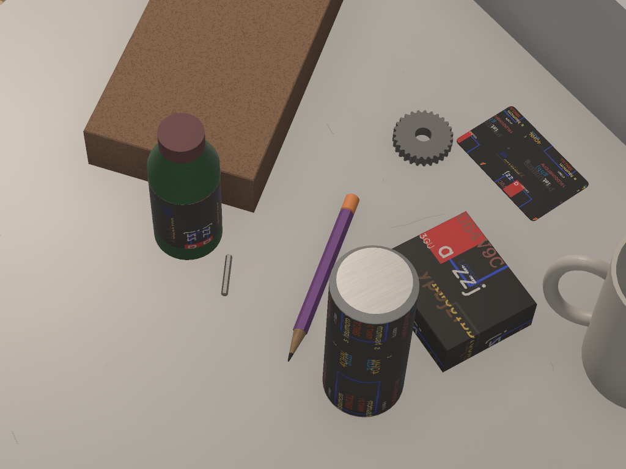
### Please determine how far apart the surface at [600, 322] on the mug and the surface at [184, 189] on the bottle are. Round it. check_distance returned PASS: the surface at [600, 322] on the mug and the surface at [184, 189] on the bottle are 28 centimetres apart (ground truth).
28 centimetres

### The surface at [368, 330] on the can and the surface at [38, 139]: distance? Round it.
Approximately 34 centimetres

